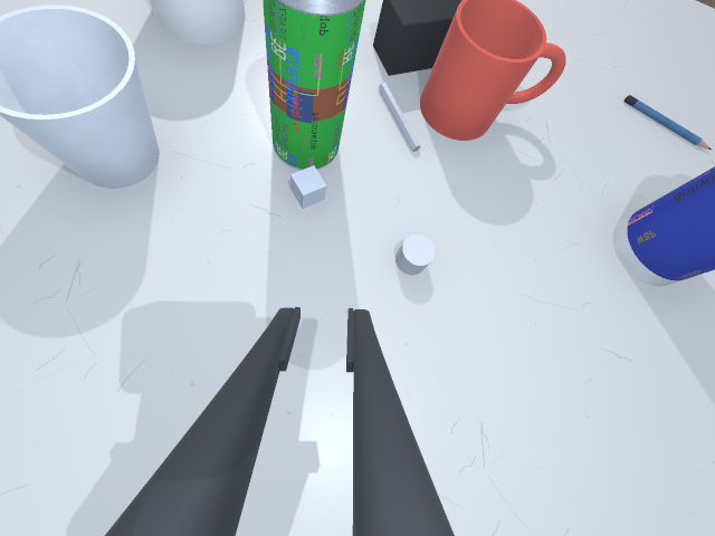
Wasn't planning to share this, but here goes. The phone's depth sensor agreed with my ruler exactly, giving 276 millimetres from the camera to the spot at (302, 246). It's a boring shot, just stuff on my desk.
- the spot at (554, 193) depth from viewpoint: 332 millimetres.
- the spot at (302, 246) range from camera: 276 millimetres.
